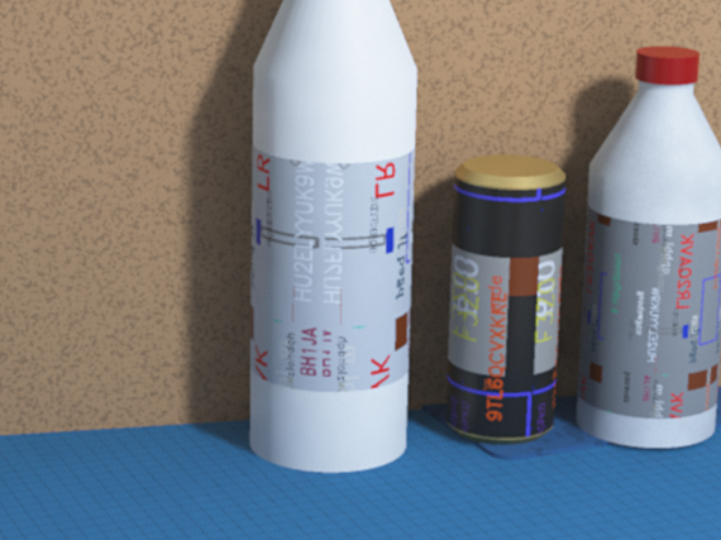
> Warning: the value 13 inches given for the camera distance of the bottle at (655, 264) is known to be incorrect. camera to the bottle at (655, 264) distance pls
42.5 inches
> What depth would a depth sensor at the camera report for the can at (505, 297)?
42.4 inches
